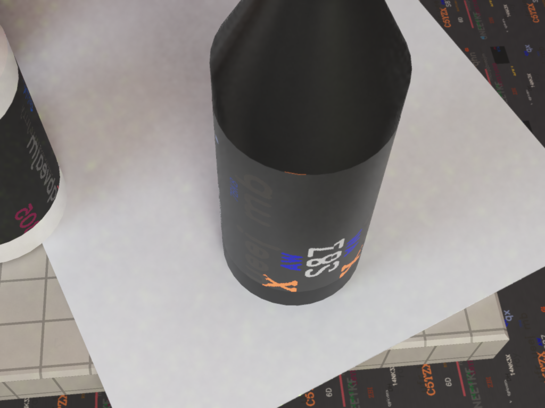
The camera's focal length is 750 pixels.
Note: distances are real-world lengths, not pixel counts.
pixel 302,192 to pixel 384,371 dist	854 mm
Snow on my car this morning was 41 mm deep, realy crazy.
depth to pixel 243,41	208 mm
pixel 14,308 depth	316 mm
